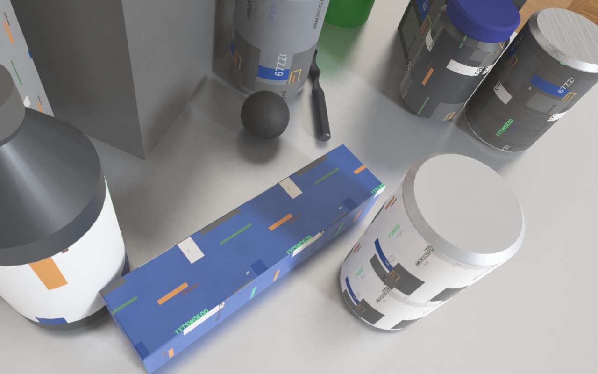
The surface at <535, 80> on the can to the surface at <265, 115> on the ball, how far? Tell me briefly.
Straight line: 217 mm.
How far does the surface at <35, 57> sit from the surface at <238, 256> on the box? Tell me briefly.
About 184 mm.
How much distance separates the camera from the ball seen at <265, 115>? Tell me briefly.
Roughly 342 mm.
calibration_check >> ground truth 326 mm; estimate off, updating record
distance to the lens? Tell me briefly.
The answer is 326 mm.
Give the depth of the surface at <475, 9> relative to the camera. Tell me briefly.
The camera is 328 mm from the surface at <475, 9>.
